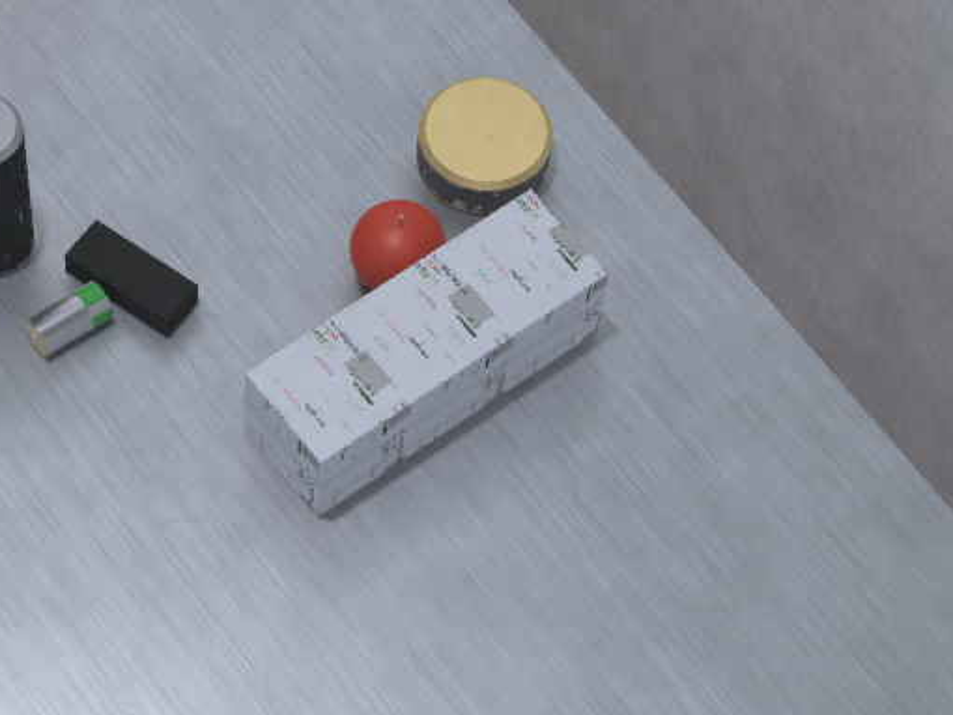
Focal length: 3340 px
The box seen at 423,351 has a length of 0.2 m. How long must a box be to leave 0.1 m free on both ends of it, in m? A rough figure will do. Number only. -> 0.4
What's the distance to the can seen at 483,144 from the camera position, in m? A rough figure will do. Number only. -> 1.8
